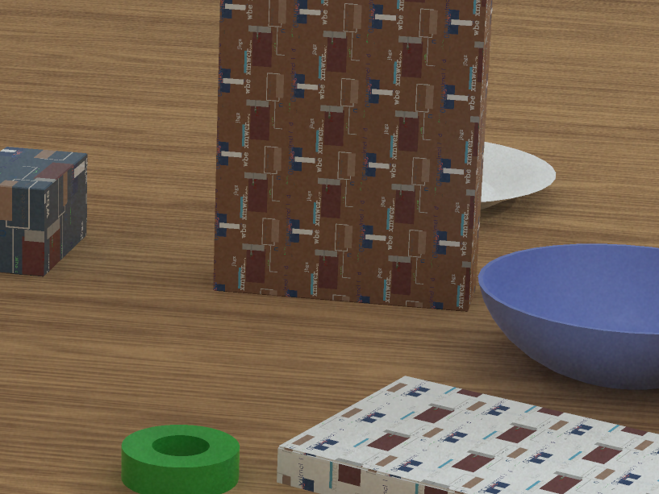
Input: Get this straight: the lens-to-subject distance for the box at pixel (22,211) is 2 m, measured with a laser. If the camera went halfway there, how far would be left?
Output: 1 m
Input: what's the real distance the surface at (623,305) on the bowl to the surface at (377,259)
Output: about 0.21 m
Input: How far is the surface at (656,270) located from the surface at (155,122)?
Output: about 0.83 m
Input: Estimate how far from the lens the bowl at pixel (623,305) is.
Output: about 1.92 m
